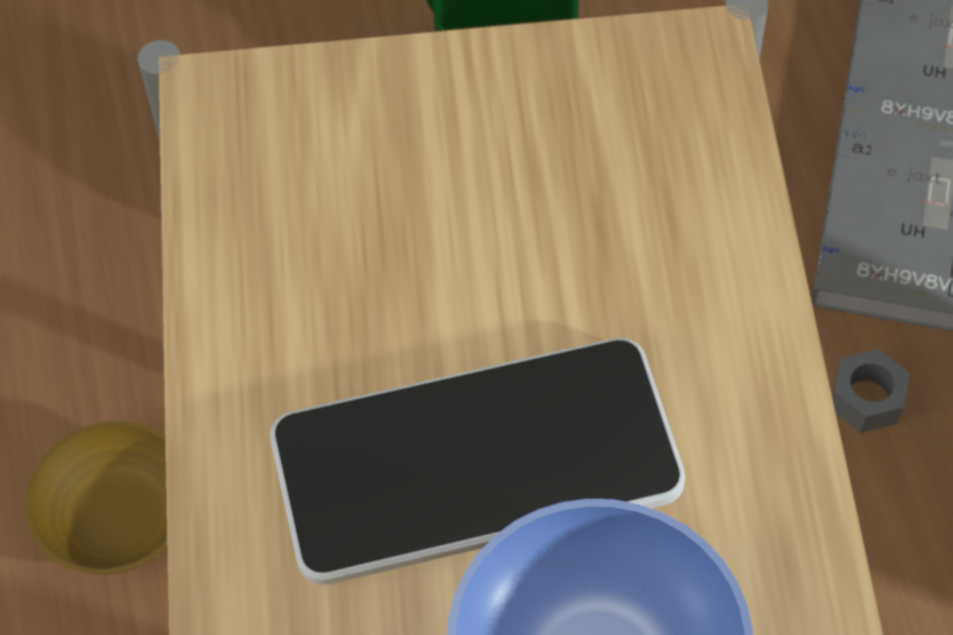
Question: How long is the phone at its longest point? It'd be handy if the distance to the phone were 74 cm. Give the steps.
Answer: Distance from the camera: about 74.0 cm
Edge pixels: (284, 503), (664, 414)
Size in pixels = sqrt((664 - 284)^2 + (503 - 414)^2) = 390 px
Focal length: about 1950 px
True size = distance from the camera * size in pixels / focal length = 74.0 * 390 / 1950 = 14.8 cm
